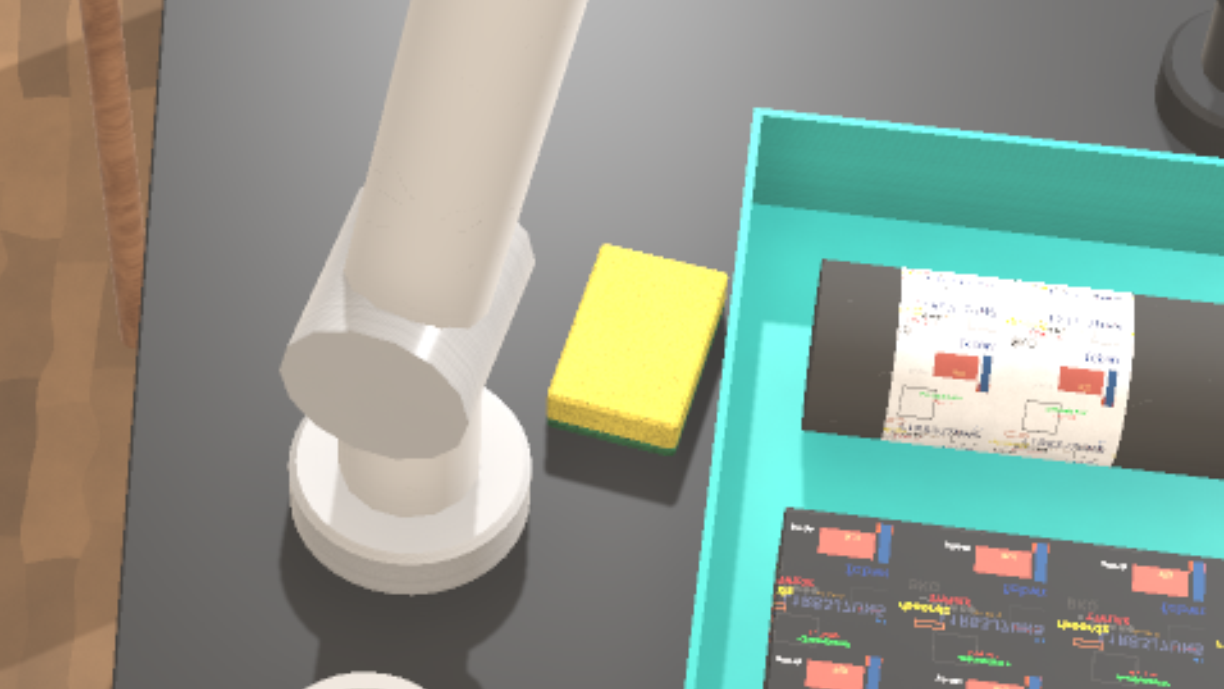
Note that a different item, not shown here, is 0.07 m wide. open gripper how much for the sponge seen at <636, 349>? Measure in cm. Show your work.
Depth ≈ 172.4 cm
Edge pixels: (572, 328), (701, 370)
Apparent size = √((701 - 572)² + (370 - 328)²) = 136 px
Focal length ≈ 3340 px
True size = depth · apparent size / focal length = 172.4 · 136 / 3340 = 7.0 cm
